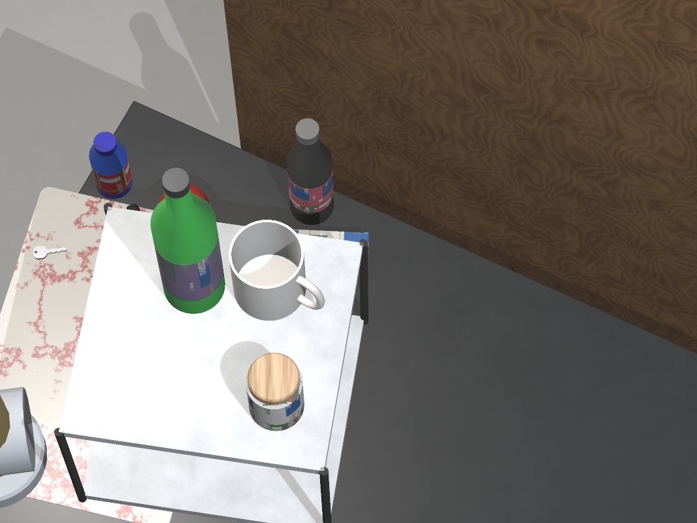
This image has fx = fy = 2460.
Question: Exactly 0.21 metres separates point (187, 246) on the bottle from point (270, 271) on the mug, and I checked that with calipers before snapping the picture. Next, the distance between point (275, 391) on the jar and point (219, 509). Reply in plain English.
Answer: The vector from point (275, 391) on the jar to point (219, 509) has a length of 0.35 metres.

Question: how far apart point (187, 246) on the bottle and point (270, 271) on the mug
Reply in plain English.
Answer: Going straight from point (187, 246) on the bottle to point (270, 271) on the mug covers 0.21 metres.

